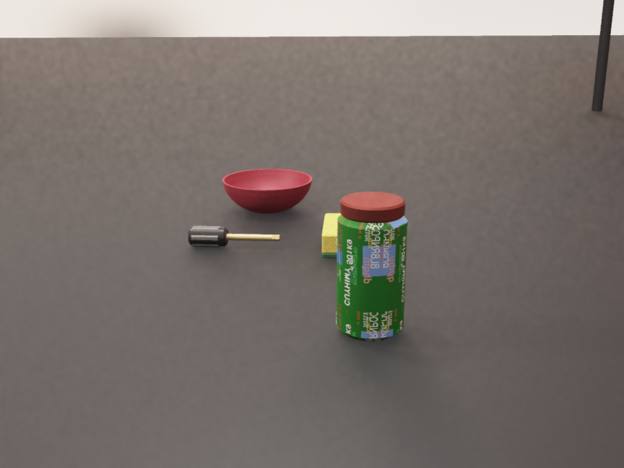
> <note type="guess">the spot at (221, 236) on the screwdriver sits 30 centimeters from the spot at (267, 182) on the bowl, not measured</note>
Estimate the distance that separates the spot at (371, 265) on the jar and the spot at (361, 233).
Around 3.3 centimeters.
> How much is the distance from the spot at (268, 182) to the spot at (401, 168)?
Around 32.2 centimeters.
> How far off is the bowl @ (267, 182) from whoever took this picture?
Around 125.7 centimeters.
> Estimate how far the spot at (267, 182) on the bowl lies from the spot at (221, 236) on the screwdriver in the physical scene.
Around 26.3 centimeters.
